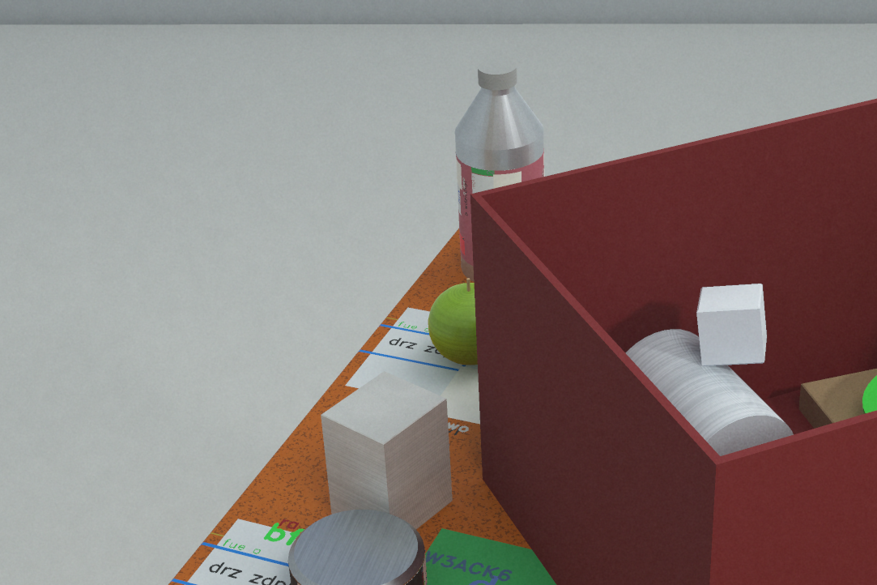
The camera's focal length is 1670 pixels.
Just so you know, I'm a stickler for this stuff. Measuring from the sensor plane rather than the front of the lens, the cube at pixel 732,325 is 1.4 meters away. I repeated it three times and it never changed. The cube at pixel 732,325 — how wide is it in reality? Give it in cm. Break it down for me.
Distance from the camera = 140.0 cm (as stated)
Edges: (698, 327), (765, 323)
Size in the image = sqrt((765 - 698)^2 + (327 - 323)^2) = 67 px
True size = distance from the camera * size in the image / focal length = 140.0 * 67 / 1670 = 5.6 cm
